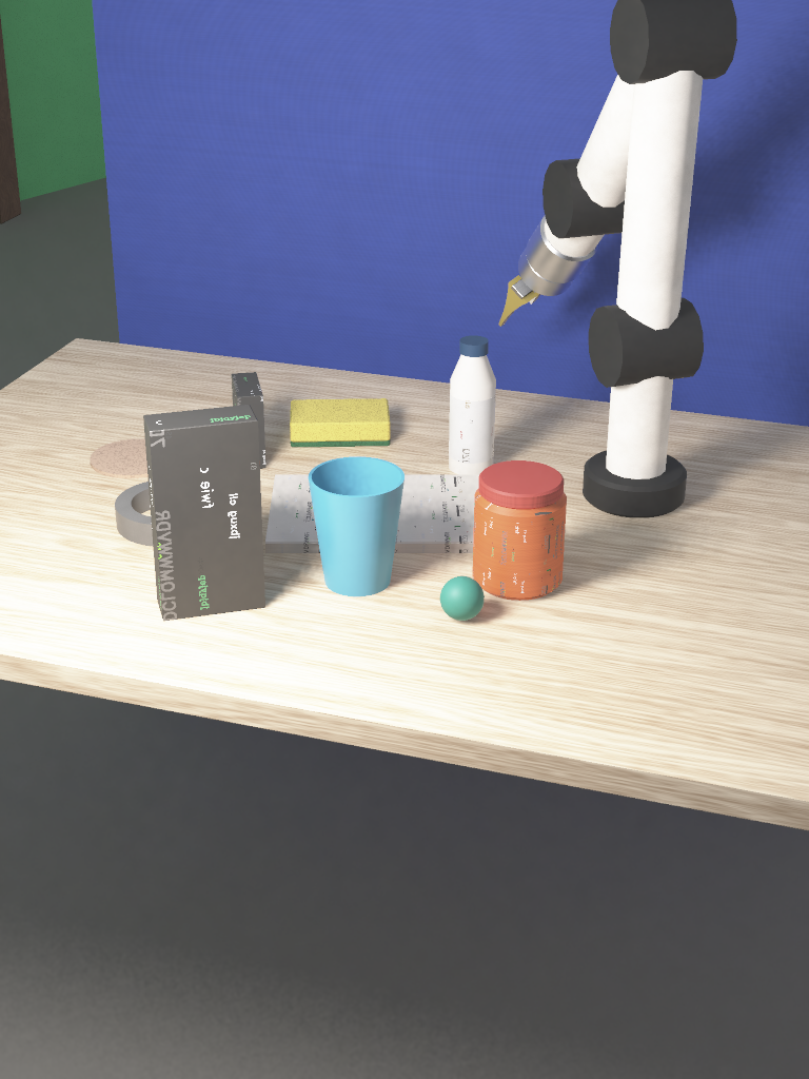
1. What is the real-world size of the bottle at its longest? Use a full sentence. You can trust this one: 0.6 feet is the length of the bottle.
Along its longest axis, the bottle measures 0.6 feet.
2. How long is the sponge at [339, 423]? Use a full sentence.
The overall length of the sponge at [339, 423] works out to 0.4 feet.
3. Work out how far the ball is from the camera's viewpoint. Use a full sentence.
Measured from the camera, the ball is 5.7 feet away.
